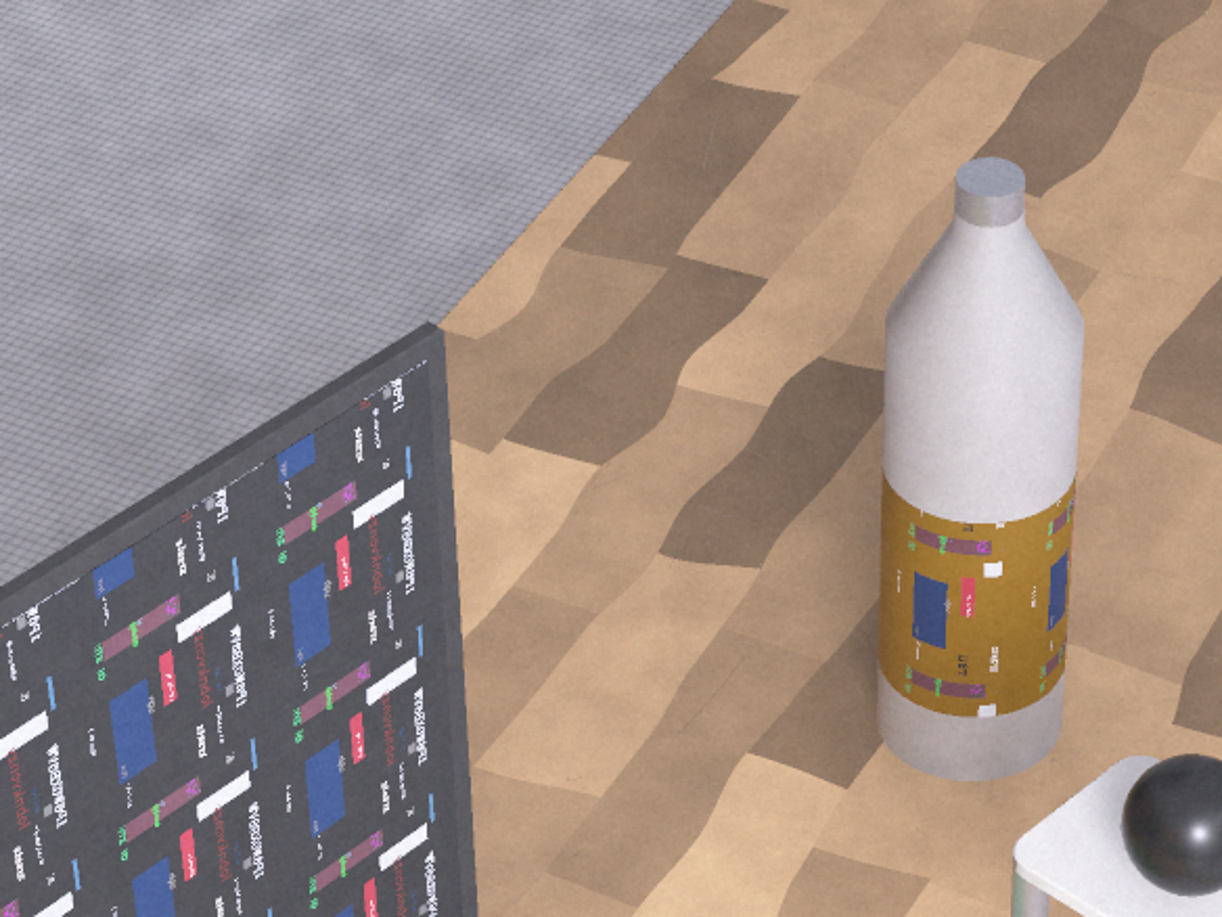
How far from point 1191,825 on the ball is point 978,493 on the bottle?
0.28 metres
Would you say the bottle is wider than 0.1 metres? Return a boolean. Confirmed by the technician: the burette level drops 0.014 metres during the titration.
false
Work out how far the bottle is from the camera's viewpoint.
1.99 metres
